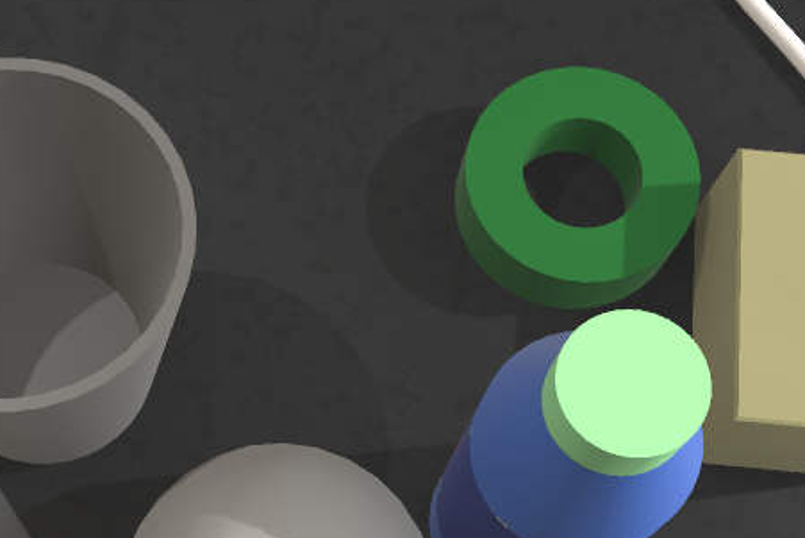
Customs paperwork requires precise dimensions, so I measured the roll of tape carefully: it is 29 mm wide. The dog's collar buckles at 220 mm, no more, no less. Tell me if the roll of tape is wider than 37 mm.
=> no
